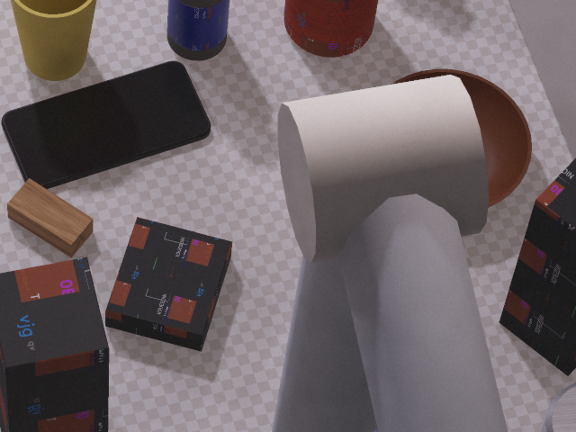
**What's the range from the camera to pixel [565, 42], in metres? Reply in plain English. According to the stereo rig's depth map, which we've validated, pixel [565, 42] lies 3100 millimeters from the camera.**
The depth of pixel [565, 42] is 3.1 m.

